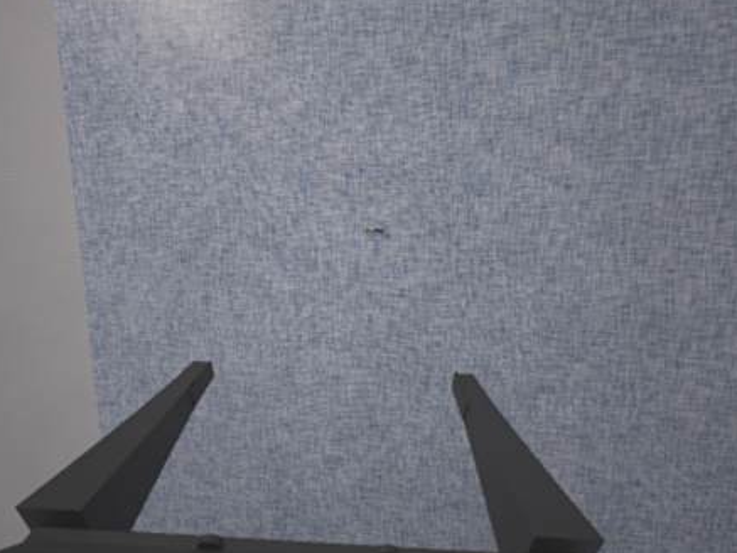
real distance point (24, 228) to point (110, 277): 1.577 m.
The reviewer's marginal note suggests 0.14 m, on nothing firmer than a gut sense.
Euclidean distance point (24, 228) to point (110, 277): 1.577 m.
